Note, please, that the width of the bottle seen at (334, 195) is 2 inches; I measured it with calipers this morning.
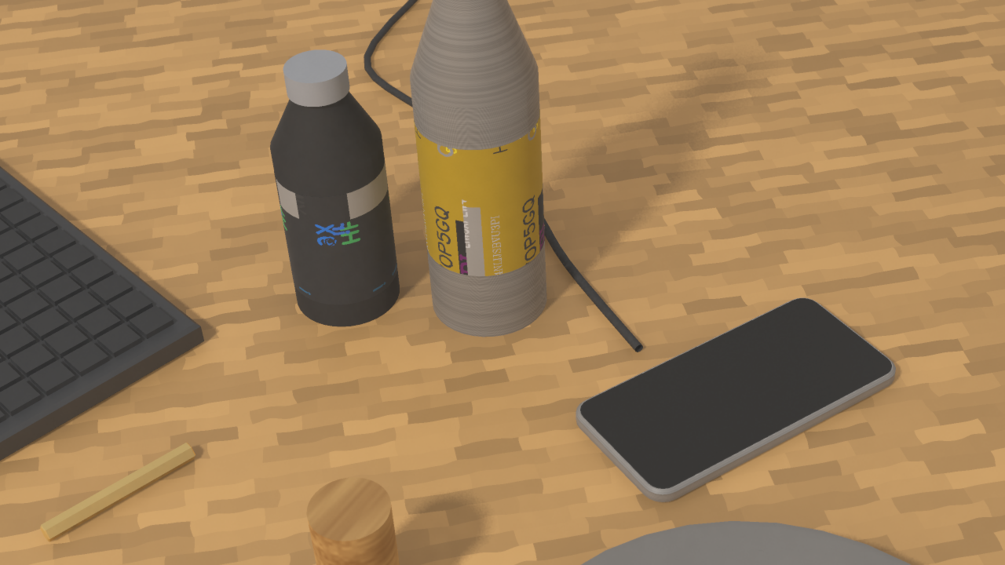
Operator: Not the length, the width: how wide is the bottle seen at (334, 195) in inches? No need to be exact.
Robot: 2 inches
